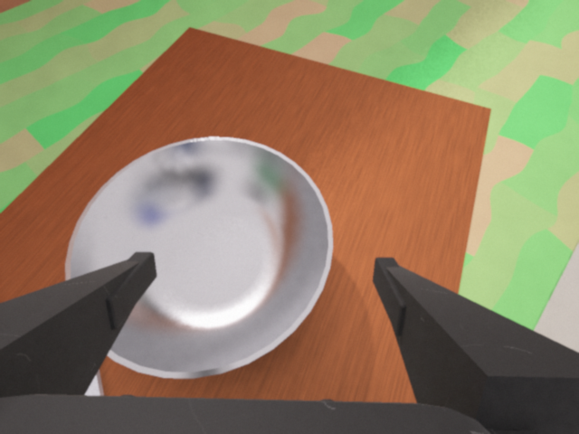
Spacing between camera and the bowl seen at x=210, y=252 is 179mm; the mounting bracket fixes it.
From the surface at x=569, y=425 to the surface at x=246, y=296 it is 136mm.
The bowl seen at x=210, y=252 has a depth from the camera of 179mm.
